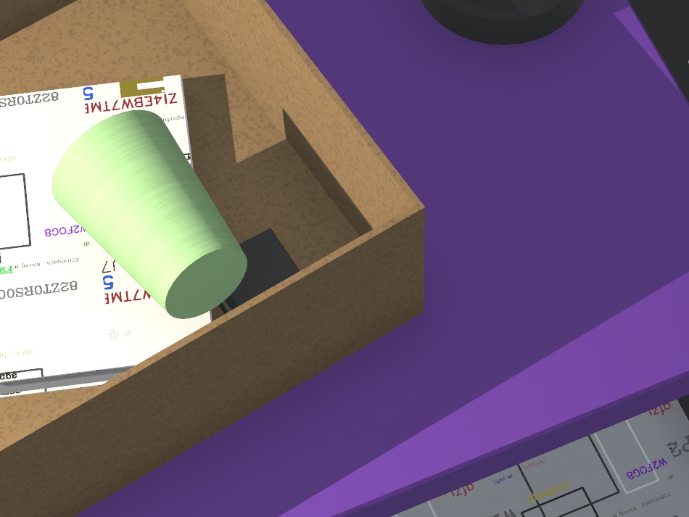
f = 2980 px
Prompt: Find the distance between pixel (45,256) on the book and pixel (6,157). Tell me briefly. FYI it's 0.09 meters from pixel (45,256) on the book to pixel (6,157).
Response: 0.09 meters

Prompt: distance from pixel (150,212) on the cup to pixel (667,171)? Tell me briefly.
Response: It comes to 0.41 meters.

